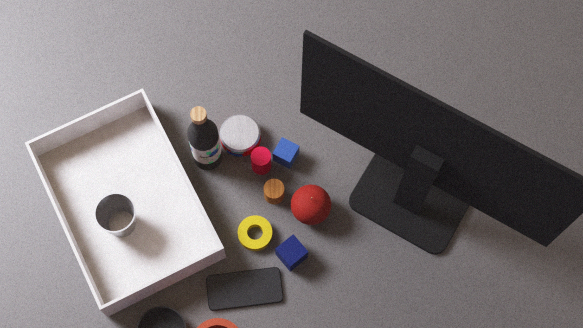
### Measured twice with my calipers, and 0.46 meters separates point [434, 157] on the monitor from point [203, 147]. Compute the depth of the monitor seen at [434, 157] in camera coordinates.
1.62 meters

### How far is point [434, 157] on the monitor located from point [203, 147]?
0.46 meters

